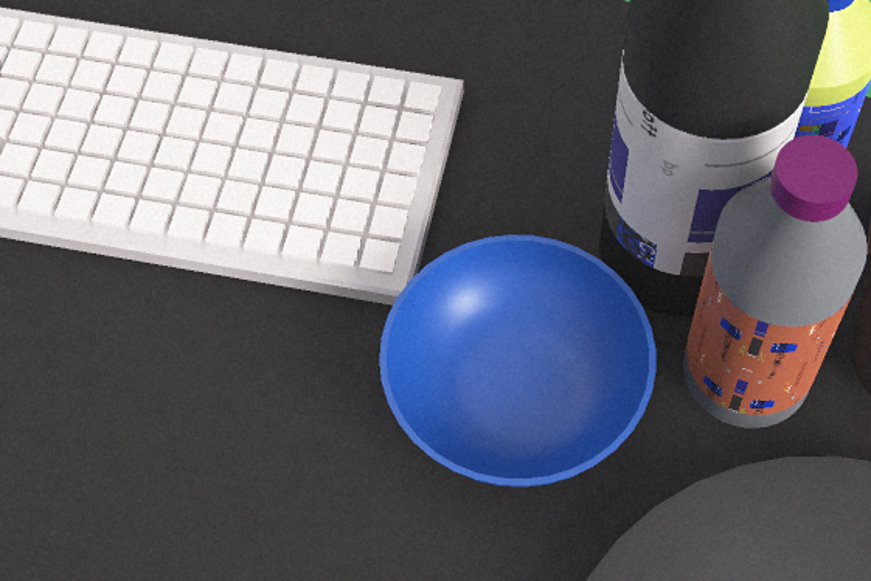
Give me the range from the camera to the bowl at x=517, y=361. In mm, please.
Maybe 673 mm.
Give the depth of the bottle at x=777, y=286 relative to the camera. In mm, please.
That's 555 mm.
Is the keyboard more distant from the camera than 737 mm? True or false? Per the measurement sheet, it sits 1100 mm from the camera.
True
